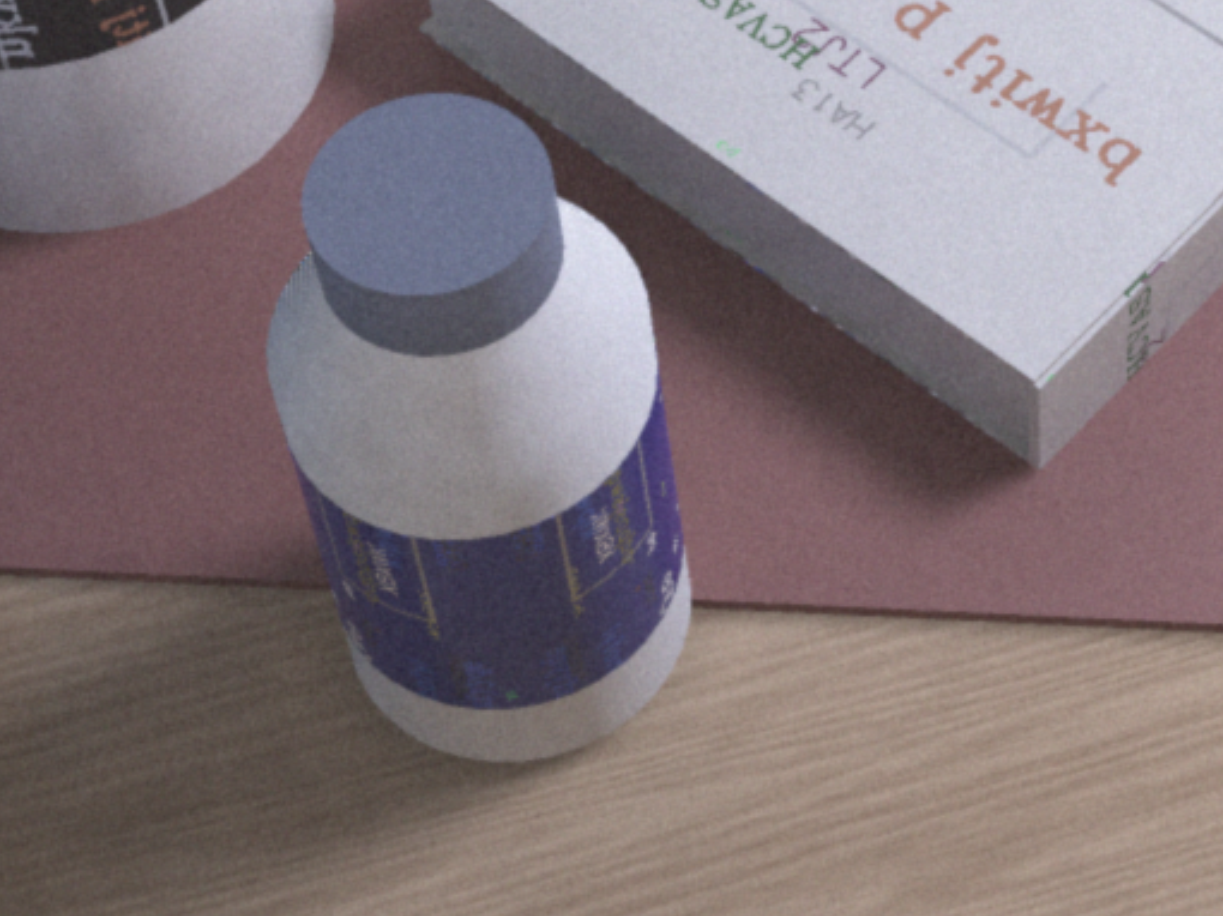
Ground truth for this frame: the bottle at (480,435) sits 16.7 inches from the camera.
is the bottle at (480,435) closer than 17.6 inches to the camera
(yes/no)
Yes.
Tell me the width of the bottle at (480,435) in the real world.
Roughly 1.7 inches.
